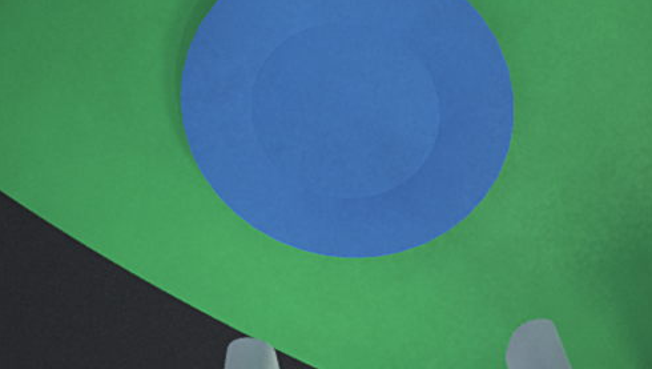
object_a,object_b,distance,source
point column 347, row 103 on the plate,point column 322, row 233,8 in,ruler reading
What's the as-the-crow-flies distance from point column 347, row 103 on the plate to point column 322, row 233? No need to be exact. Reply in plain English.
It comes to 8 in.
